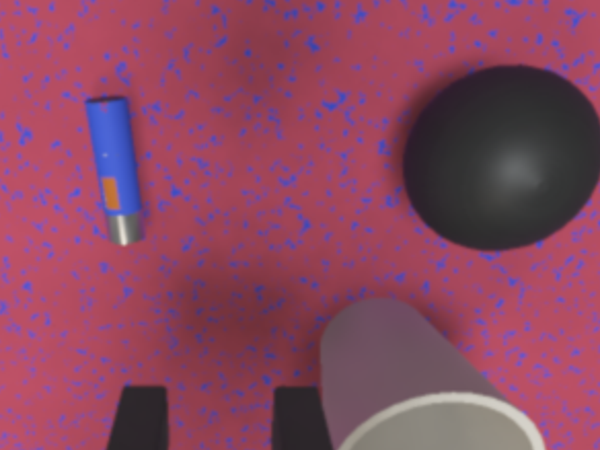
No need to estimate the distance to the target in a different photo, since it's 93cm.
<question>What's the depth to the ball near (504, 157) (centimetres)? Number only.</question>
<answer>16.1</answer>
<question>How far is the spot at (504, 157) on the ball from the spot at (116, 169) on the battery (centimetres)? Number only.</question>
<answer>12</answer>
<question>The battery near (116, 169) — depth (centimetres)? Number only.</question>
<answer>18.6</answer>
